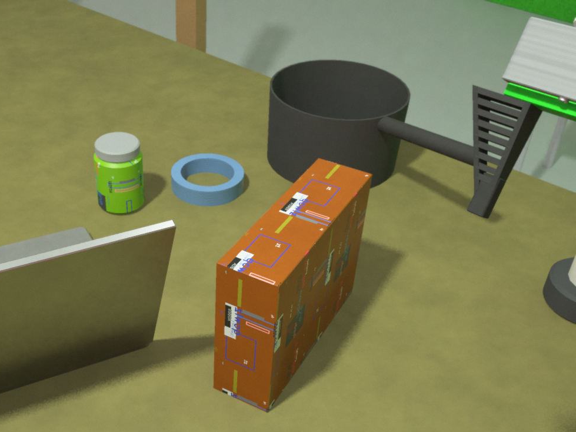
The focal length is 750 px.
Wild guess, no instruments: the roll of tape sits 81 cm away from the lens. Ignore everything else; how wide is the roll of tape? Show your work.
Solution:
Depth ≈ 103.9 cm
Edge pixels: (171, 180), (243, 180)
Size in pixels = 243 − 171 = 72 px
Real size = depth × size in pixels / focal length = 103.9 × 72 / 750 = 10.0 cm
